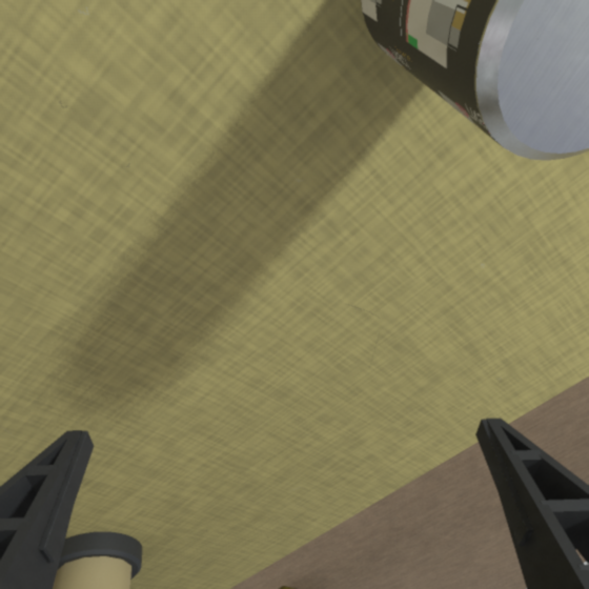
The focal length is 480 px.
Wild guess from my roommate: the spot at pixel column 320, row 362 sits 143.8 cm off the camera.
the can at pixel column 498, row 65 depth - 12.7 cm.
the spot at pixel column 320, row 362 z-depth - 37.3 cm.
